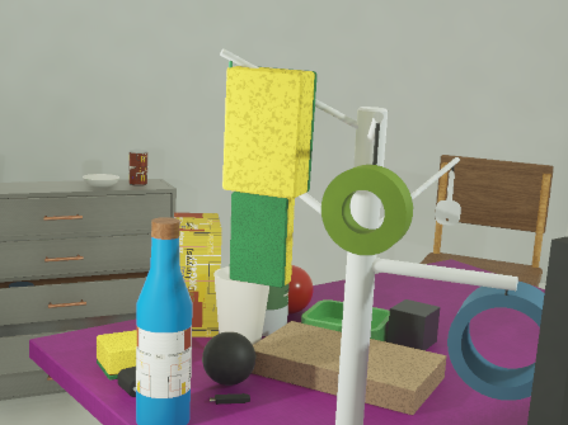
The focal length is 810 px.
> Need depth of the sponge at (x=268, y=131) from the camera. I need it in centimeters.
69.1 centimetres.
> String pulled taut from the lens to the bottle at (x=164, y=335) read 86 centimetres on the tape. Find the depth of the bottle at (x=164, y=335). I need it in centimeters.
86 centimetres.
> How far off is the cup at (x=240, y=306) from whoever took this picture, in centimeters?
107.8 centimetres.
